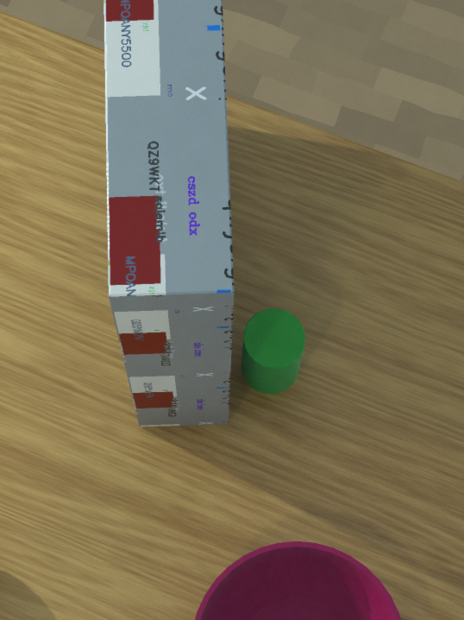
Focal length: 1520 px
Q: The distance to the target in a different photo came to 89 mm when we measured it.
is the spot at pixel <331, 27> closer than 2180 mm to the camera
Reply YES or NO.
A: YES
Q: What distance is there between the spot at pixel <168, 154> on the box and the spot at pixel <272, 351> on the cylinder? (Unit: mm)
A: approximately 220 mm
